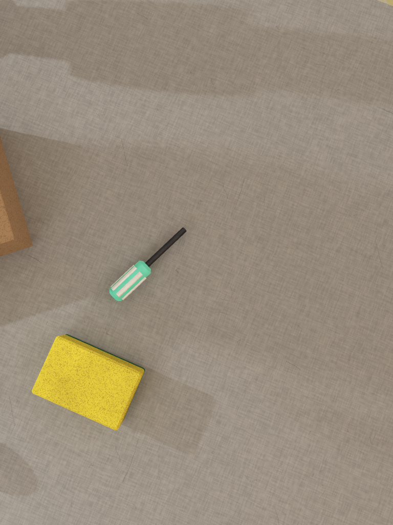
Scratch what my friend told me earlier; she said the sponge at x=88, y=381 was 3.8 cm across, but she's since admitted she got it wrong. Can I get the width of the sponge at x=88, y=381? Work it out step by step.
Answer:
Distance from the camera ≈ 44.5 cm
Endpoints: (74, 411), (102, 349)
Span in the image = √((102 - 74)² + (411 - 349)²) = 68 px
Focal length ≈ 440 px
Actual span = distance from the camera × span in the image / focal length = 44.5 × 68 / 440 = 6.9 cm
